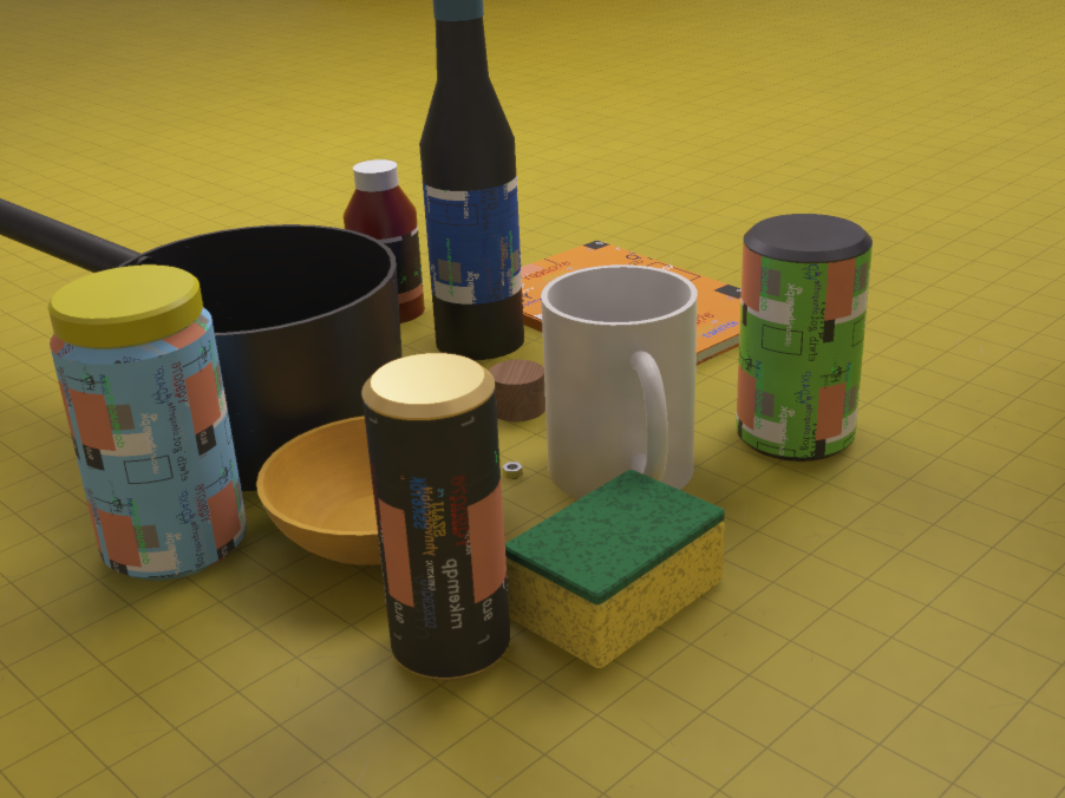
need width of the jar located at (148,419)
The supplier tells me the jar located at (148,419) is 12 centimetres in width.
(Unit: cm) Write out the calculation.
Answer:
Physical span ≈ 12.0 cm (your figure)
Answer: 12.0 cm
